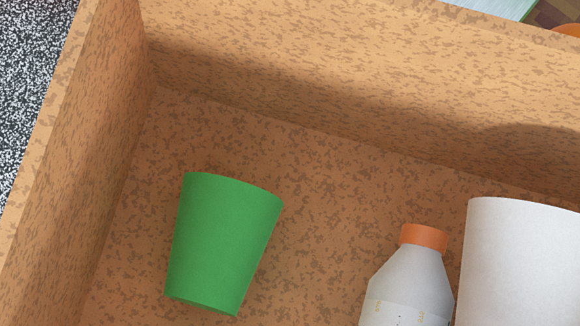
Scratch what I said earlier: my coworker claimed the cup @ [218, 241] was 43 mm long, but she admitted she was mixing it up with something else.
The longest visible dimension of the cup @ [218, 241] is 80 mm.
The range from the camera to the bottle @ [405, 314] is 496 mm.
